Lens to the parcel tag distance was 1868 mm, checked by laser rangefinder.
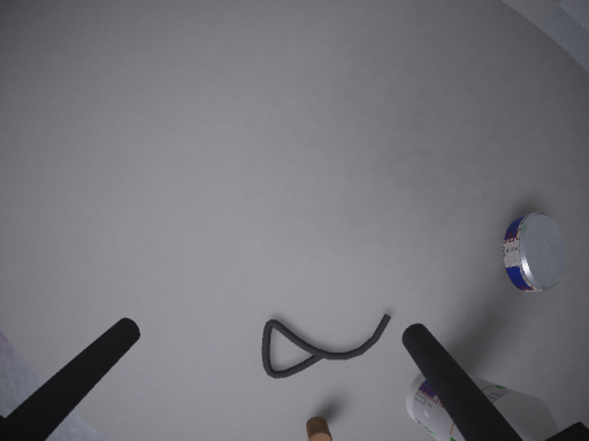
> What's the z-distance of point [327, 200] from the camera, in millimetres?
approximately 262 mm
